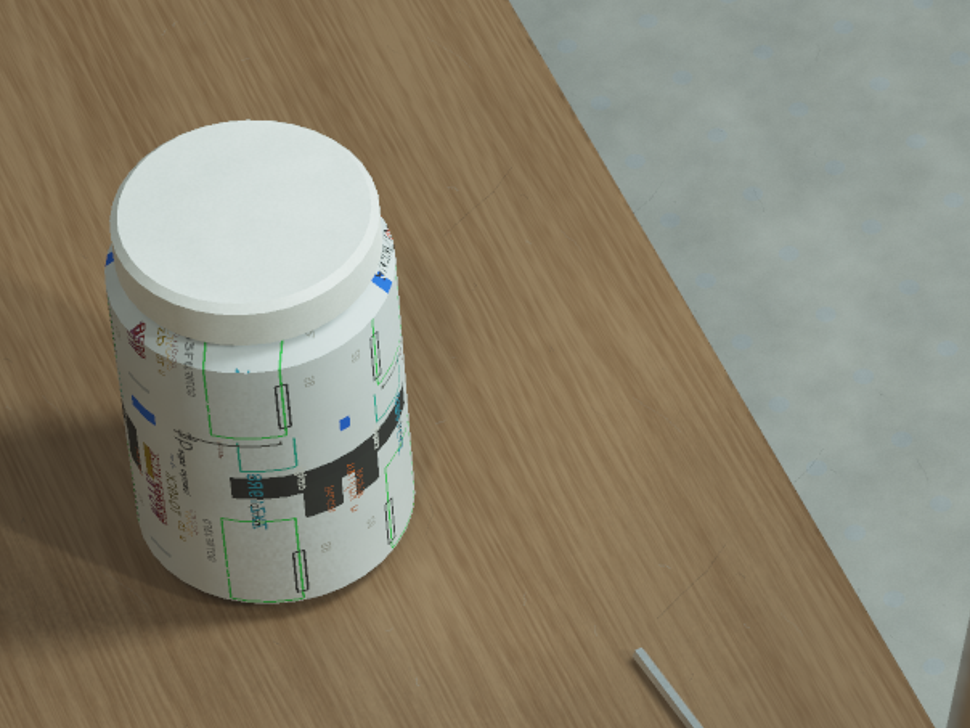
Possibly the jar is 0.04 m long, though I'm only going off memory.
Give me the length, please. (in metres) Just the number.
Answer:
0.13
